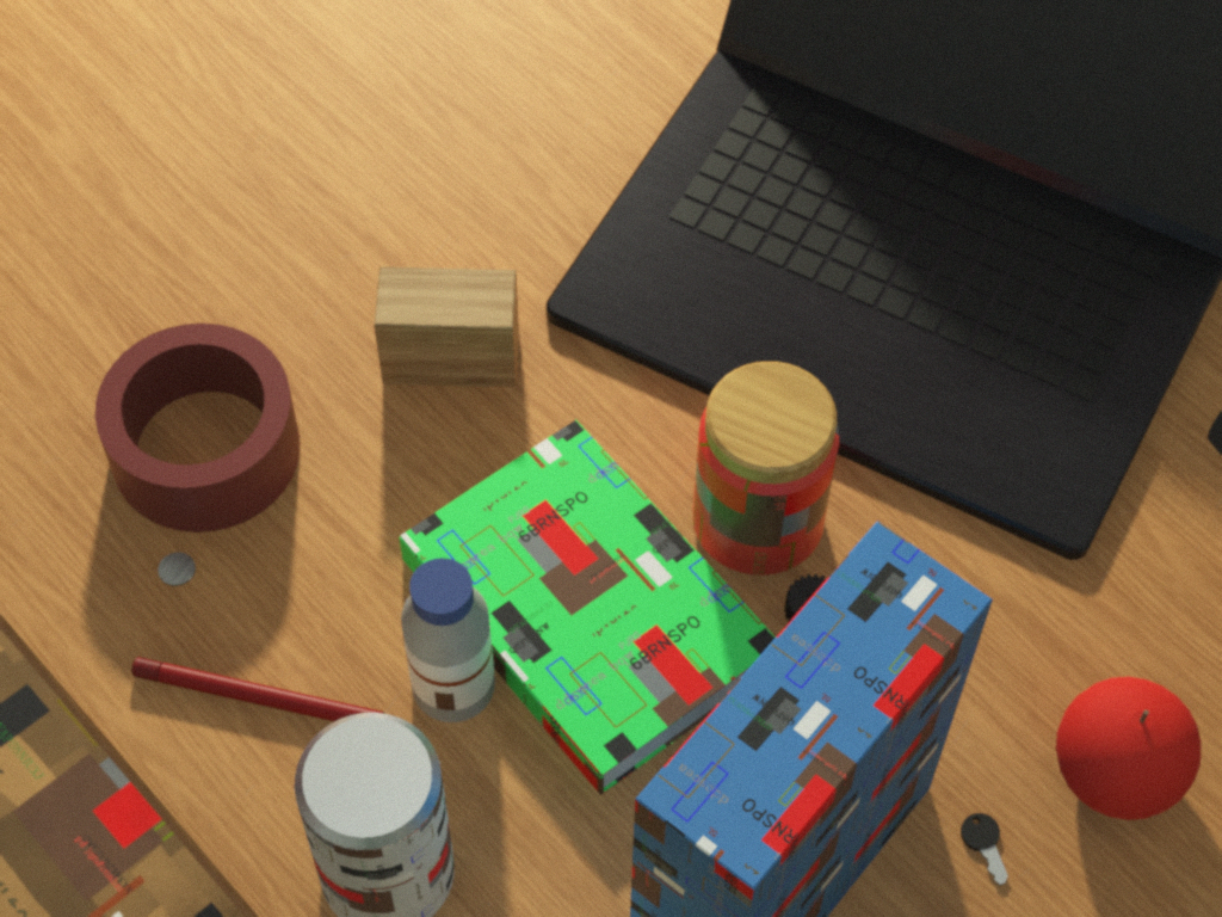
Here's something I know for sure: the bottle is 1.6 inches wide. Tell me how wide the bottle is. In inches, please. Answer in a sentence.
The physical width of the bottle comes out to 1.6 inches.
